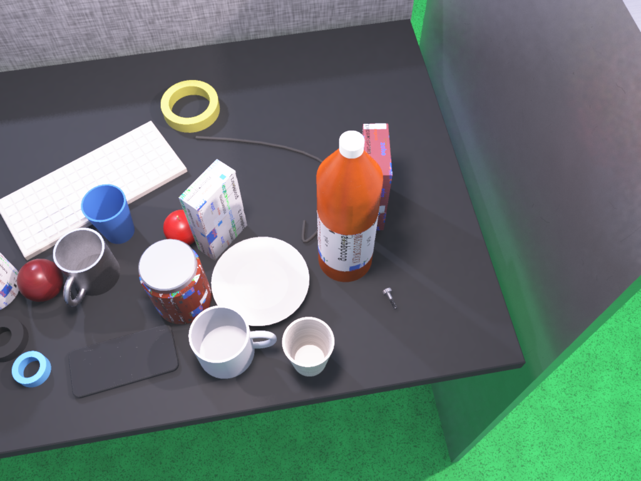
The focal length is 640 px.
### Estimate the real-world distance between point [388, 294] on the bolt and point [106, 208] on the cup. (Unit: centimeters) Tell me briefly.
They're about 48.1 centimetres apart.

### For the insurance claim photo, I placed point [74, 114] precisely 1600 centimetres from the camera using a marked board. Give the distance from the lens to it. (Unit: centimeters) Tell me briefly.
That 1600 centimetres doesn't fit this picture. I'd estimate 118.9 centimetres.

